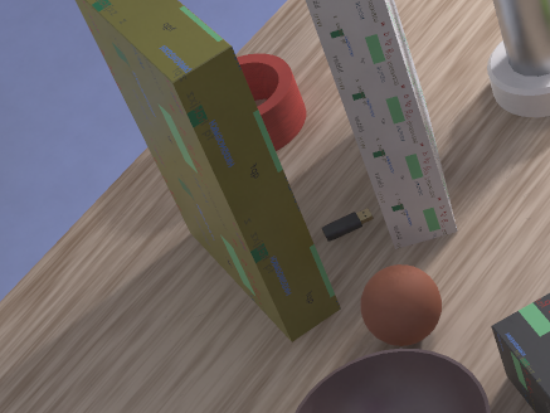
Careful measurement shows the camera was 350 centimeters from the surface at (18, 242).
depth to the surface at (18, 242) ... 350 centimeters
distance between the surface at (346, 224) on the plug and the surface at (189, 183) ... 21 centimeters
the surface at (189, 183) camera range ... 168 centimeters
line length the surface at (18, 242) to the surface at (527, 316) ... 216 centimeters
